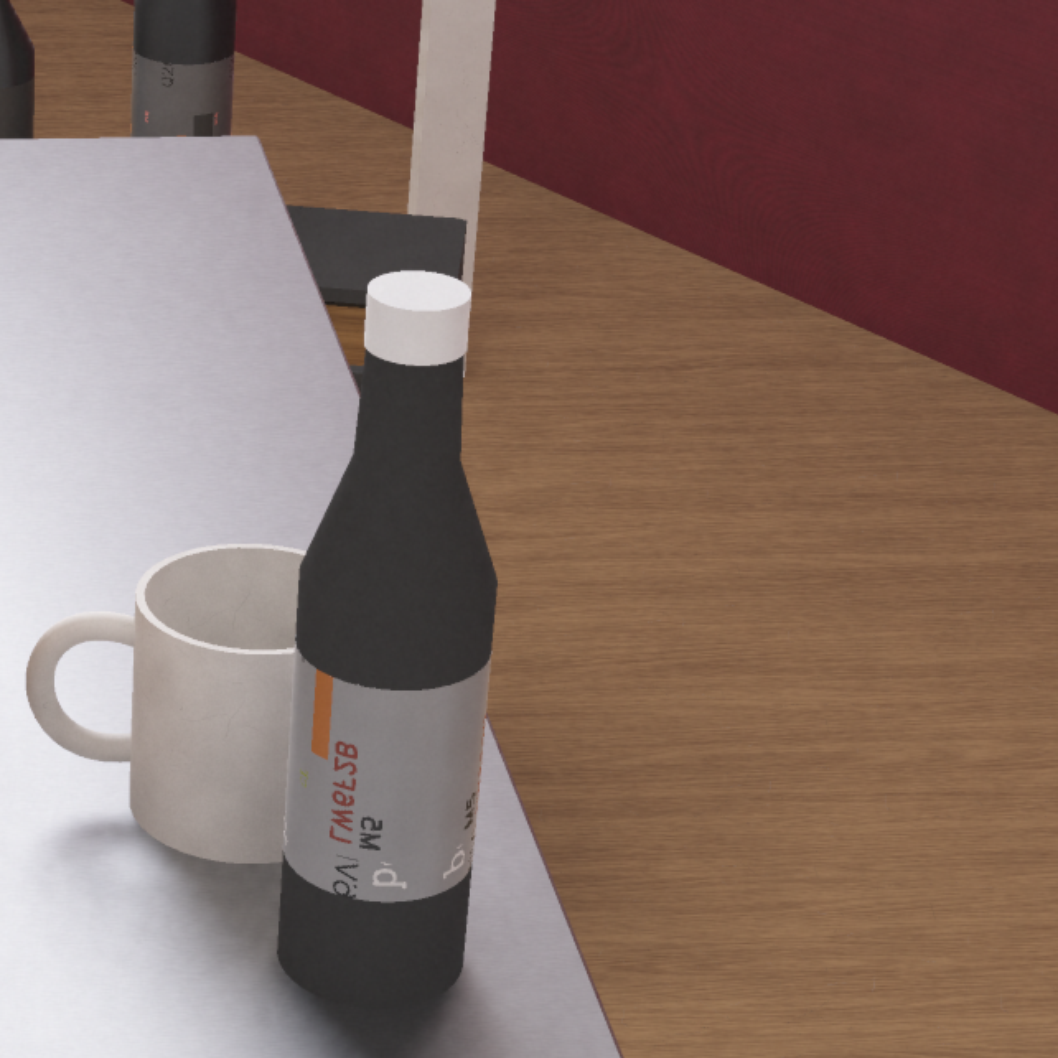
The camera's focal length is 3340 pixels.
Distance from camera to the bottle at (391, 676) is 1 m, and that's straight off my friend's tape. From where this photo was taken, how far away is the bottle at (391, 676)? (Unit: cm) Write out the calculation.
Distance: about 100.0 cm (as stated)
Answer: 100.0 cm
